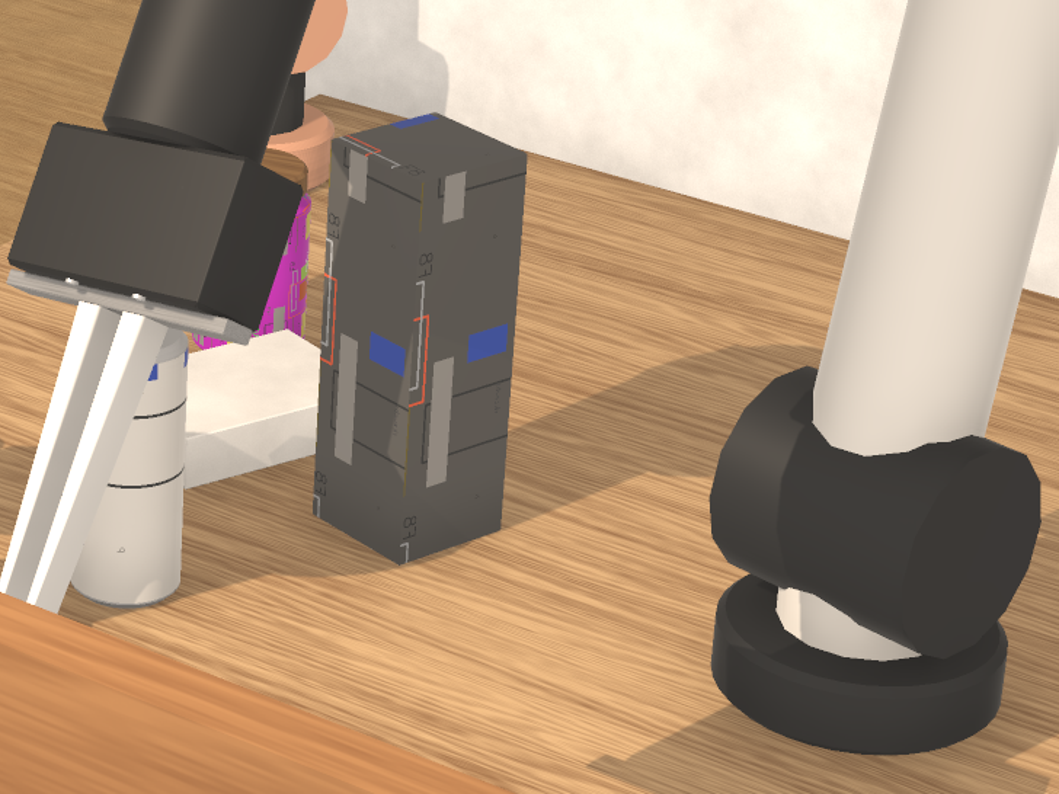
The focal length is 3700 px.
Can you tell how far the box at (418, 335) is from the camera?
1.8 m
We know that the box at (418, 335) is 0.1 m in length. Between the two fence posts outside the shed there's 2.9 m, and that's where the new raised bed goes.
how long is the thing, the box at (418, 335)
0.1 m
